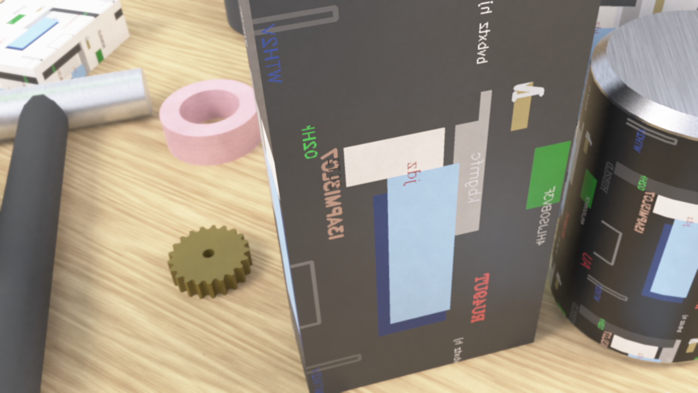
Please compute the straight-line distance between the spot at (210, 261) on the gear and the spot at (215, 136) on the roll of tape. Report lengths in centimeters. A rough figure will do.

8

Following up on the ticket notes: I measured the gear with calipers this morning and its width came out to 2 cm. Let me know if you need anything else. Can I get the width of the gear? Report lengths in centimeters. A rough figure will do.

2

